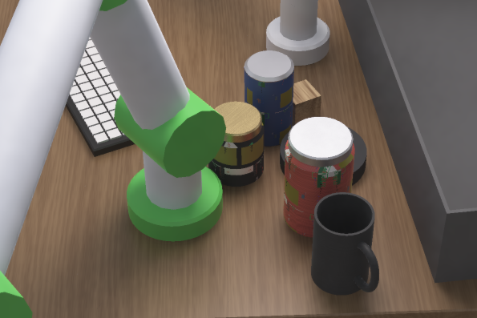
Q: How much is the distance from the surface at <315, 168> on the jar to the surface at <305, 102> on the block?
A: 24 centimetres
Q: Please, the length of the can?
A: It's 13 centimetres long.
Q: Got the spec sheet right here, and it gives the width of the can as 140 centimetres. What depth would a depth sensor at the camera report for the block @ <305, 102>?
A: The depth is 149 centimetres.
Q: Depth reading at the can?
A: The camera is 141 centimetres from the can.
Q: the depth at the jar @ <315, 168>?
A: Its depth is about 127 centimetres.
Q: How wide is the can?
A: That 140 centimetres doesn't fit this picture. I'd estimate 6 centimetres.
